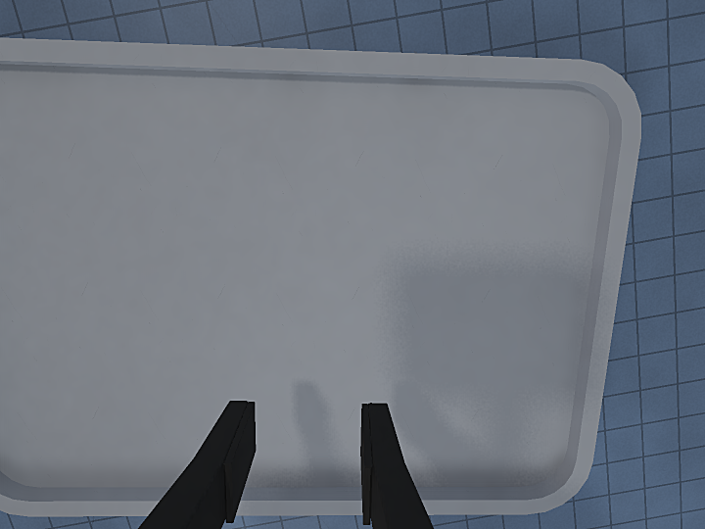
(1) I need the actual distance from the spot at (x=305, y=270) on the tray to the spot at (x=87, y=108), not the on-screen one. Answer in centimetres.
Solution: Approximately 9.4 centimeters
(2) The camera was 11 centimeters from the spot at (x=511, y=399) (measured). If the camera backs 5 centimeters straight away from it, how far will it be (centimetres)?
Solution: 16 centimeters
